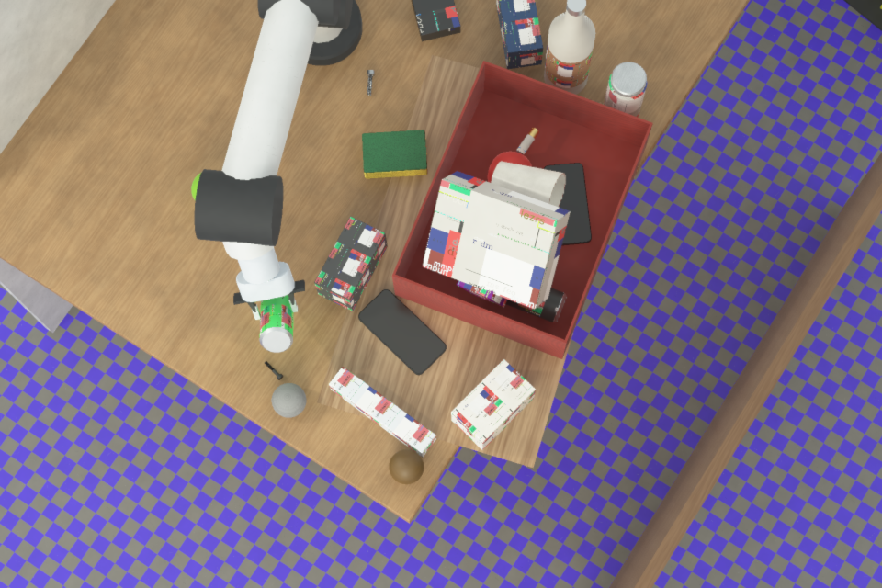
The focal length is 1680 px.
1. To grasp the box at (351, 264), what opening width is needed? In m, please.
0.08 m.
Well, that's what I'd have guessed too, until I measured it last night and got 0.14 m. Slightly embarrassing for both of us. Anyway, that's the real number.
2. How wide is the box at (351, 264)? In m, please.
0.14 m.
